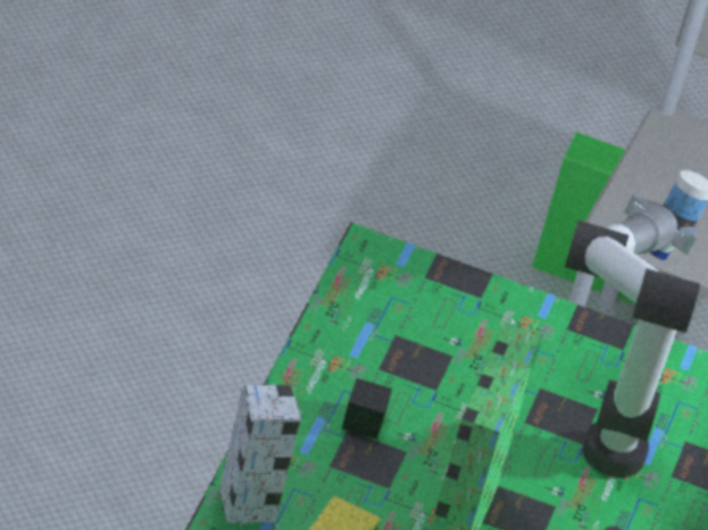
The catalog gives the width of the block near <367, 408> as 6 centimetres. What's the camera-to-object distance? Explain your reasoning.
Actual size ≈ 6.0 cm (given)
Edges: (348, 402), (384, 413)
Size in pixels = √((384 − 348)² + (413 − 402)²) = 38 px
Focal length ≈ 3900 px
Distance = focal length × actual size ÷ size in pixels = 3900 × 6.0 ÷ 38 = 615.8 cm
